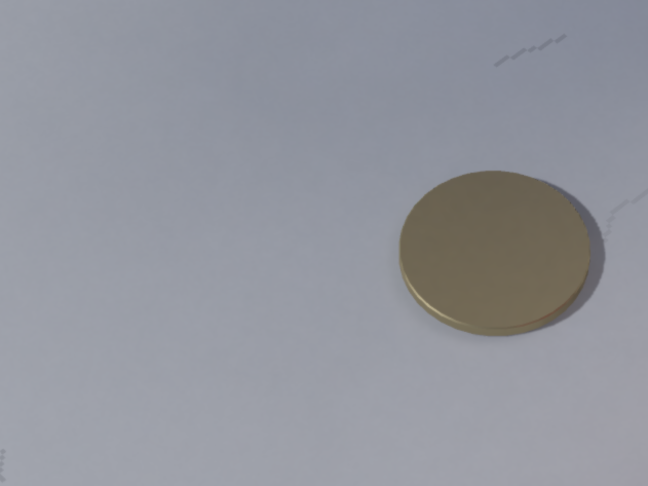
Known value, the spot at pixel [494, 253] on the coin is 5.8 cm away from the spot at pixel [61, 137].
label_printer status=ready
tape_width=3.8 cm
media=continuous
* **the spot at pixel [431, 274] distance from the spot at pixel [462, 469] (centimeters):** 2.7
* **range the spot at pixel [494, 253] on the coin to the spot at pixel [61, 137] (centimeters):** 5.8
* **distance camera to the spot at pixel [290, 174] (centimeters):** 42
